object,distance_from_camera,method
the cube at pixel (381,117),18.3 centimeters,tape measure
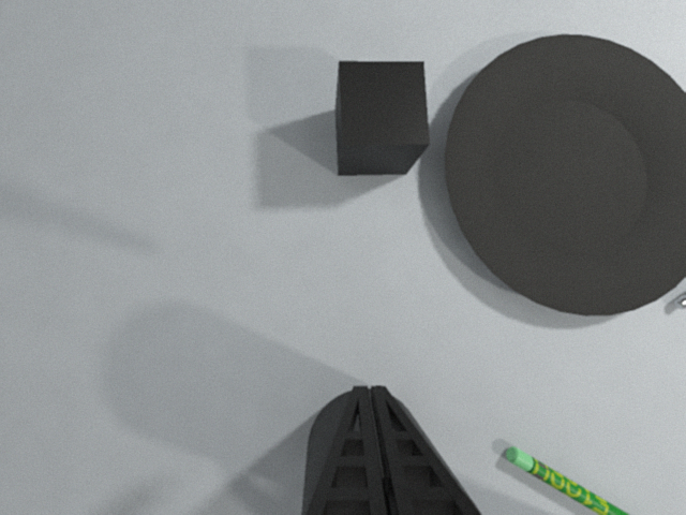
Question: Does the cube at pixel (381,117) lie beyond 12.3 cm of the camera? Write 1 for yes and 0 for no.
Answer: 1

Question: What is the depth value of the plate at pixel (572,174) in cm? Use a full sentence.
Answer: Relative to the camera, the plate at pixel (572,174) sits at a depth of 23.8 cm.

